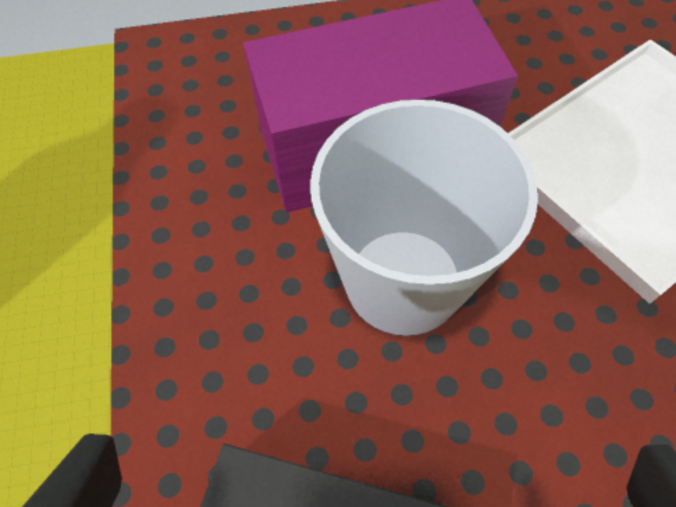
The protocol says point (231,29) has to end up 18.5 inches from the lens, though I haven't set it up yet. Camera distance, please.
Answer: 14.3 inches.
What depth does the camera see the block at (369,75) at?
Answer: 10 inches.
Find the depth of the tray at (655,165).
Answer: 11.7 inches.
